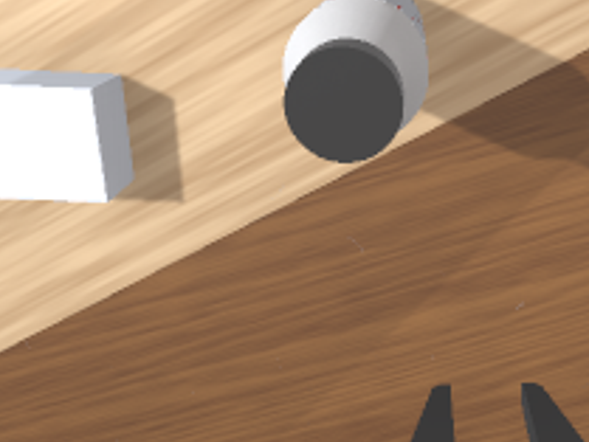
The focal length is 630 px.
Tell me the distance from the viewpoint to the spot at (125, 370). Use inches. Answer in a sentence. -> That's 14.6 inches.
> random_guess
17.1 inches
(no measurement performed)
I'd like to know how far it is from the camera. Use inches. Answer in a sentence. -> The camera is 14.6 inches from the spot at (125, 370).
